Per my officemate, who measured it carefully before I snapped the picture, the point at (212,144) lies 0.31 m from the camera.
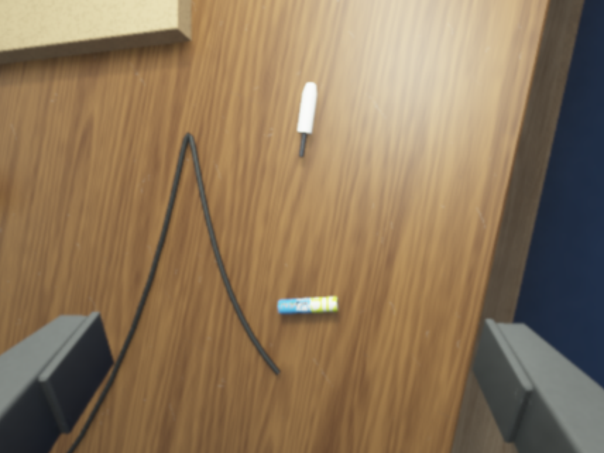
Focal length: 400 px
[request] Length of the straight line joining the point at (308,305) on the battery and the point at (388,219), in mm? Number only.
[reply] 83
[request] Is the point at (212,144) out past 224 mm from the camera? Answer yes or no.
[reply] yes
